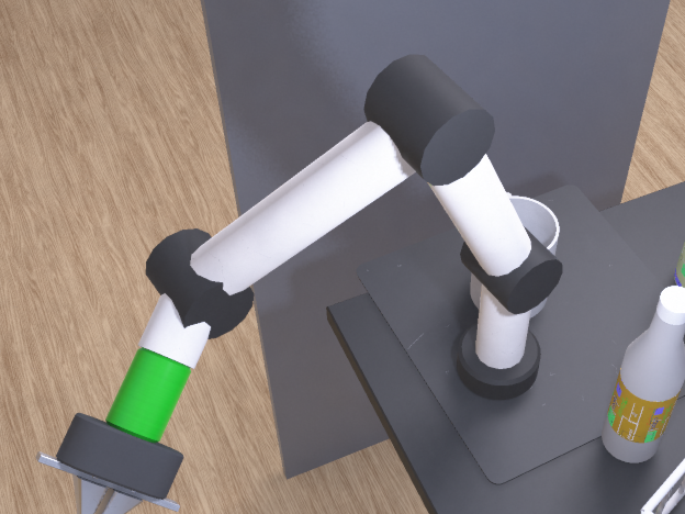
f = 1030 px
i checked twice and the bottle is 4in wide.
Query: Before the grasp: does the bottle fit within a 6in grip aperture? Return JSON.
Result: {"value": true}
